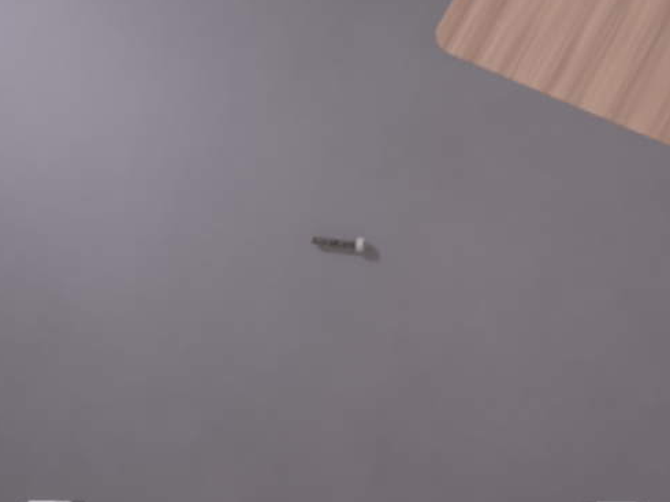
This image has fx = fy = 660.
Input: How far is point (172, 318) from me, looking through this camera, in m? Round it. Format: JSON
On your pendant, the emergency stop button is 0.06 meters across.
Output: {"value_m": 0.27}
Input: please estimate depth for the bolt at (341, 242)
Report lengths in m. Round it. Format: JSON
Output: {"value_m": 0.26}
